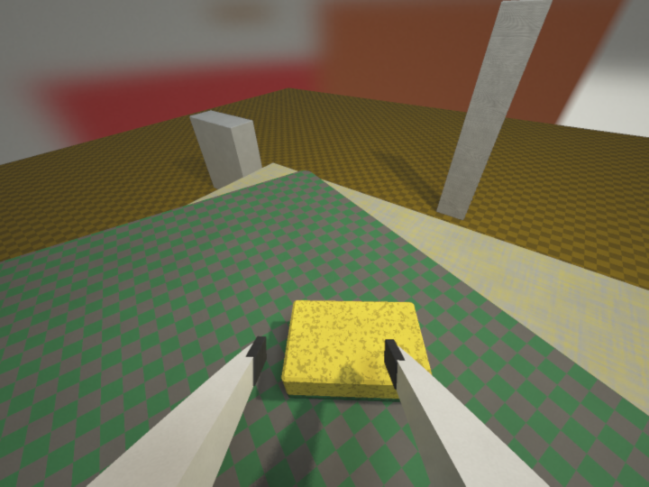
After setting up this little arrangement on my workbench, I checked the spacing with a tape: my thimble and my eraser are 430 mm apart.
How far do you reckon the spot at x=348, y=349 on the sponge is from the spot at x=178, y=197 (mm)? Roughly 2458 mm
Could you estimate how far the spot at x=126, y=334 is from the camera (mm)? Roughly 223 mm
